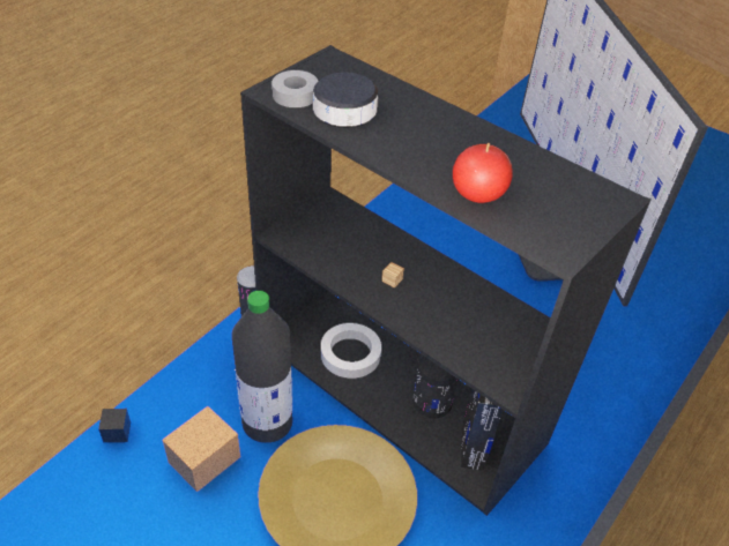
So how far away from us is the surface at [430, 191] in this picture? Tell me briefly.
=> Seen from the camera, the surface at [430, 191] lies at a depth of 913 mm.
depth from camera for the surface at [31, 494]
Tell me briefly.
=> Measured from the camera, the surface at [31, 494] is 1176 mm away.
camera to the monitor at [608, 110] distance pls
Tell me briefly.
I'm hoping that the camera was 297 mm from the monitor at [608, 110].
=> The range from the camera to the monitor at [608, 110] is 1364 mm.
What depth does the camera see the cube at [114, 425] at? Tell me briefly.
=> The distance between the lens and the cube at [114, 425] is 1228 mm.
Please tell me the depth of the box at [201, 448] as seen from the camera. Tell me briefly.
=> The range from the camera to the box at [201, 448] is 1174 mm.
